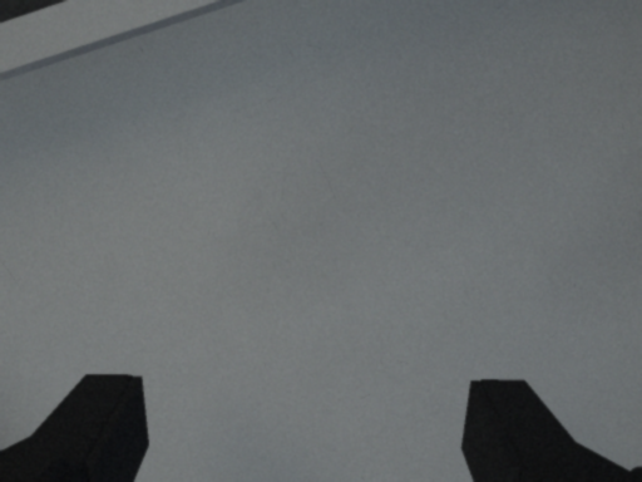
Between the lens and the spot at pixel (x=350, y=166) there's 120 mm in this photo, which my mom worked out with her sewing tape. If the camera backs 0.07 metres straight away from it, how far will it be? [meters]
0.19 metres
